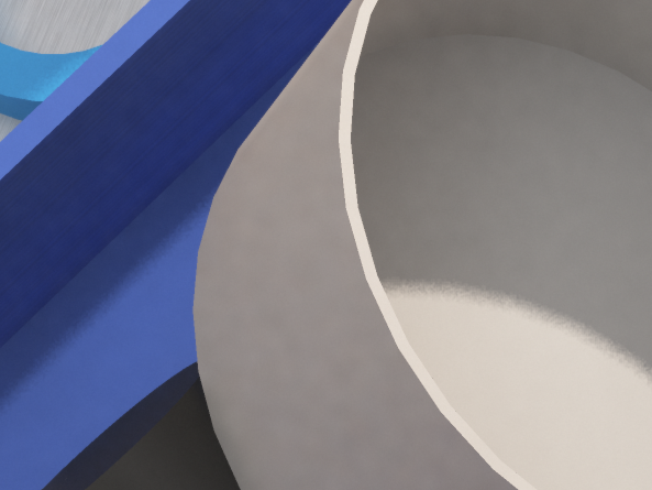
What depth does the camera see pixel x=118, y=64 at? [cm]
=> 81.2 cm.
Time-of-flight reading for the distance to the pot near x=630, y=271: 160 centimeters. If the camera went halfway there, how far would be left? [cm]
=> 80 cm.
